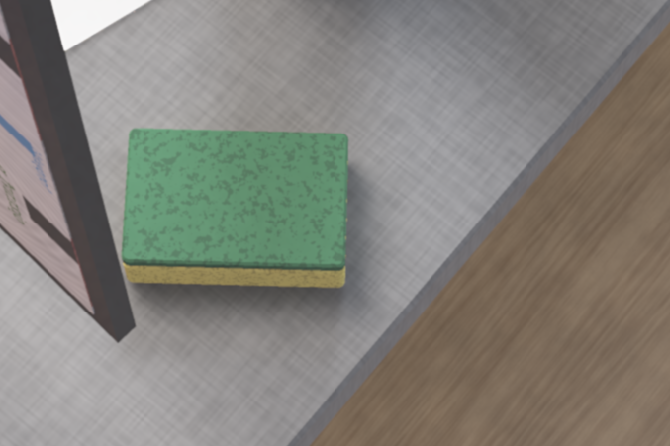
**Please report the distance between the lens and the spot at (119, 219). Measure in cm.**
Looks like 89.5 cm.

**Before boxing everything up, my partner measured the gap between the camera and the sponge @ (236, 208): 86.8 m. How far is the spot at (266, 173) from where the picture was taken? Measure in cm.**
It's about 87.3 cm away.

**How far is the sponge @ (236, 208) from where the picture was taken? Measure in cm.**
About 86.8 cm, going by the photo. Is 86.8 m a typo?

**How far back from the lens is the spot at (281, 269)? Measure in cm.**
Roughly 86.5 cm from the viewpoint.

